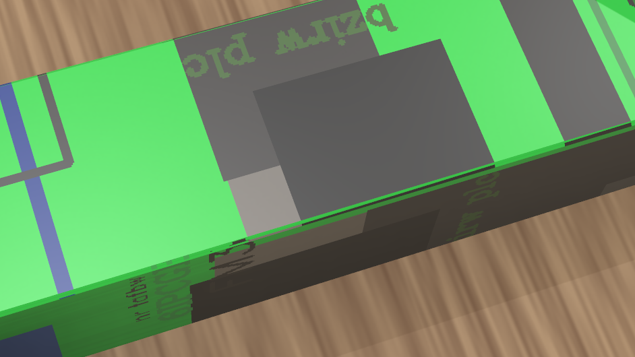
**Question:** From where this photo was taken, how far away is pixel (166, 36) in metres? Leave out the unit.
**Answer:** 0.332

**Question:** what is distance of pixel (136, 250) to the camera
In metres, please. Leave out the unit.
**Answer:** 0.27

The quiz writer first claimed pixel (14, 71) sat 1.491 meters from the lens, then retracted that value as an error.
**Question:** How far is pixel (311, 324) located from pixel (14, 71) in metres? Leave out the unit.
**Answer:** 0.089

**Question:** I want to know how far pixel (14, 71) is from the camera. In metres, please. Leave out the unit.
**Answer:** 0.326

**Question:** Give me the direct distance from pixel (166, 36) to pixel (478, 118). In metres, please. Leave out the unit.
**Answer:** 0.084

